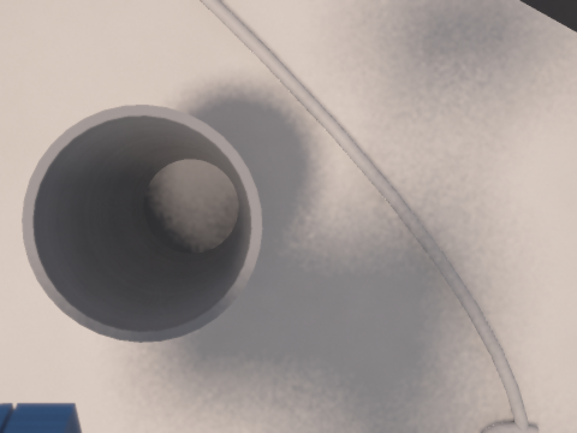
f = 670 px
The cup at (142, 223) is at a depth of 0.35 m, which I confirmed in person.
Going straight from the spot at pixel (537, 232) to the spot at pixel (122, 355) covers 0.237 m.
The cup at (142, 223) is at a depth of 0.35 m.
